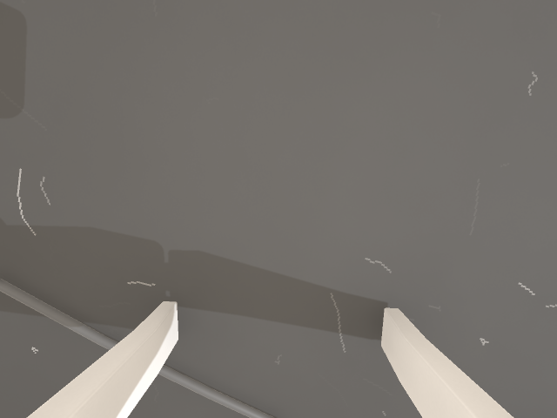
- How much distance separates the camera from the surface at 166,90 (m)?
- That's 0.119 m.
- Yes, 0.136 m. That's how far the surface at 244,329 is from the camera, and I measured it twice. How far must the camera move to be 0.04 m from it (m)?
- It works out to 0.096 m.
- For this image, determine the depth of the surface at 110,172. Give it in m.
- The depth is 0.124 m.
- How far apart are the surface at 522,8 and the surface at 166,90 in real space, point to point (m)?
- It comes to 0.14 m.
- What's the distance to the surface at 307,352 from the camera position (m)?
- 0.138 m.
